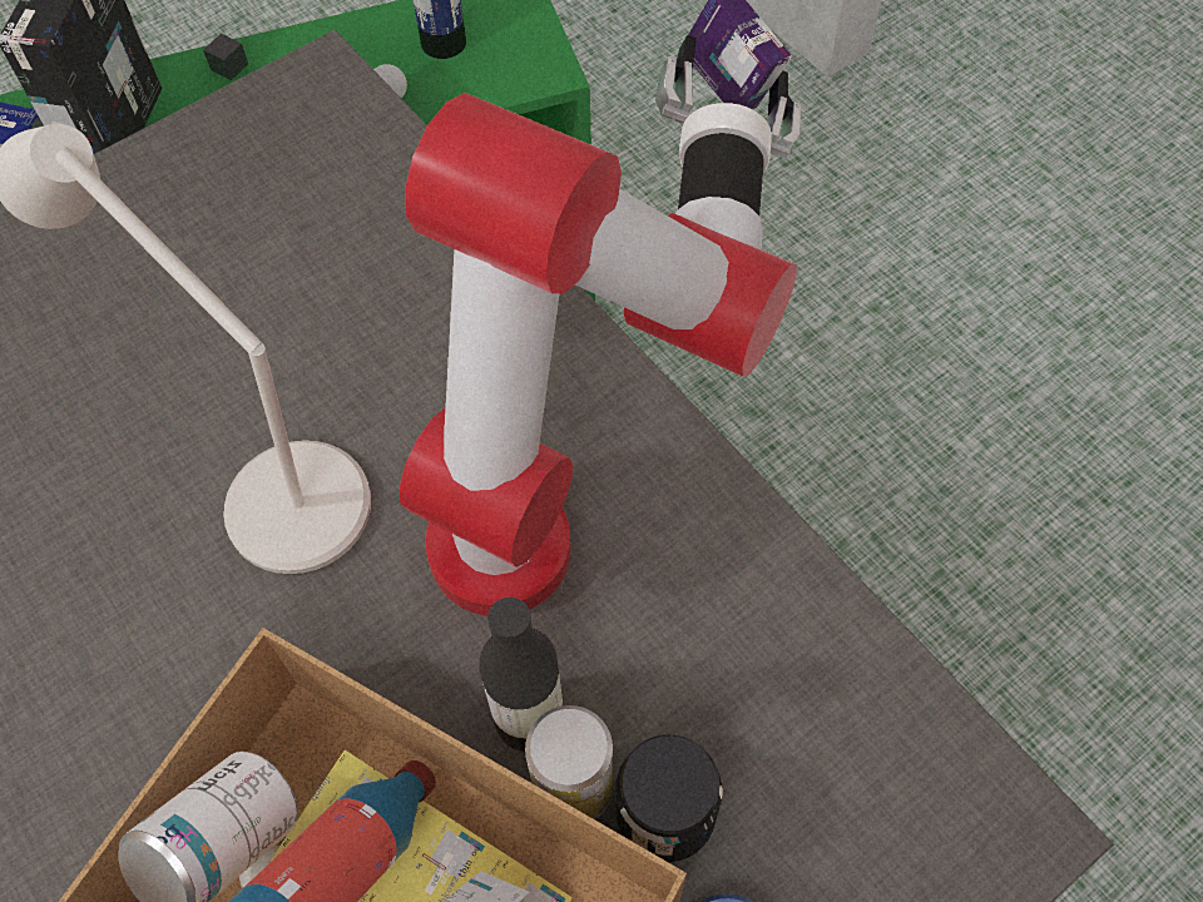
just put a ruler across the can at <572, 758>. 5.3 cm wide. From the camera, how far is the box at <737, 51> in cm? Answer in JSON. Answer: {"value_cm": 95.4}
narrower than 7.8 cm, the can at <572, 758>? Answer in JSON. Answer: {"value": true}
